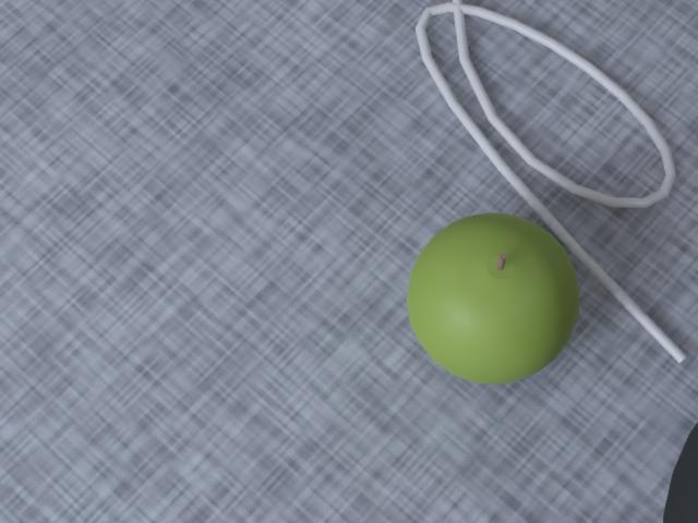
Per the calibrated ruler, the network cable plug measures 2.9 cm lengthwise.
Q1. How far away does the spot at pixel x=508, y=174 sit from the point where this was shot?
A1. approximately 56.6 cm

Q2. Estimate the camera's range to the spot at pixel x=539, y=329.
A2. approximately 48.8 cm

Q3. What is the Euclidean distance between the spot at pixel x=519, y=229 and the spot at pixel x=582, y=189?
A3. approximately 7.5 cm

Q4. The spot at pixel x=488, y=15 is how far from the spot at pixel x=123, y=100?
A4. approximately 16.5 cm

